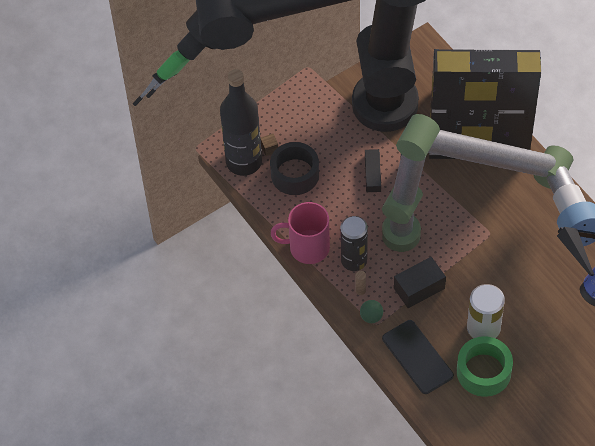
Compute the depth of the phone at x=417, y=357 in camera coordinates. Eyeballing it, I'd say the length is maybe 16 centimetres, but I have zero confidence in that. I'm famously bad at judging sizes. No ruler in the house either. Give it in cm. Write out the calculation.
Real size ≈ 15.1 cm
Opposite edges: (395, 327), (440, 386)
Size in the image = √((440 − 395)² + (386 − 327)²) = 74 px
Focal length ≈ 1850 px
Distance from the camera = focal length × real size ÷ size in the image = 1850 × 15.1 ÷ 74 = 377.5 cm
